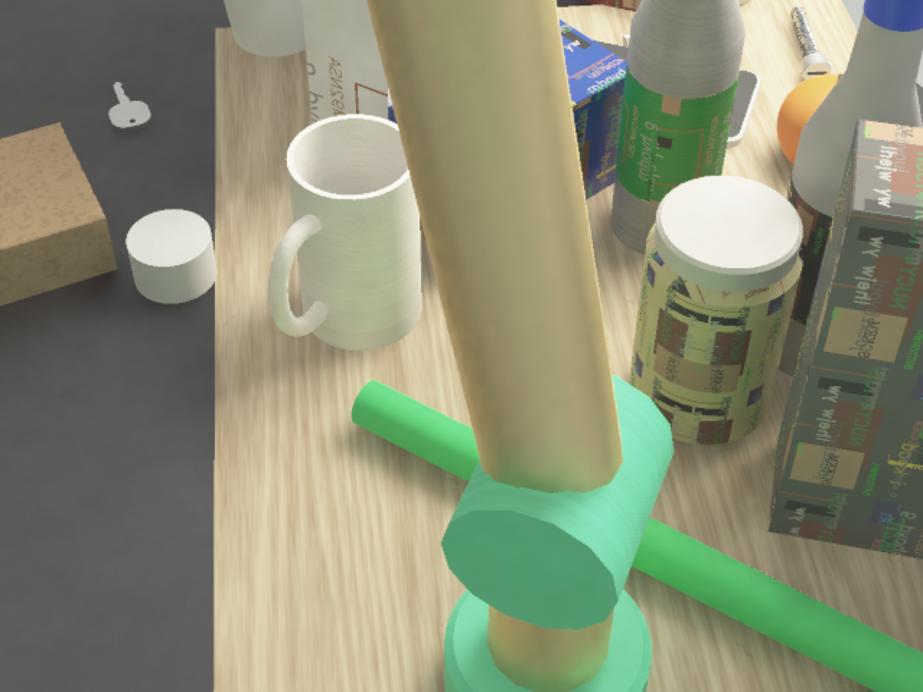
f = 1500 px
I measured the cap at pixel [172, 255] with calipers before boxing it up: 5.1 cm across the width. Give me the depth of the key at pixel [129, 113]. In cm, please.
108.6
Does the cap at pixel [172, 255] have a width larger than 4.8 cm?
Yes
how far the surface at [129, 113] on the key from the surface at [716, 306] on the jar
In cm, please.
50.1
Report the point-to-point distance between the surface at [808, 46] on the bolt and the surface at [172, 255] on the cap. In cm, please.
50.6
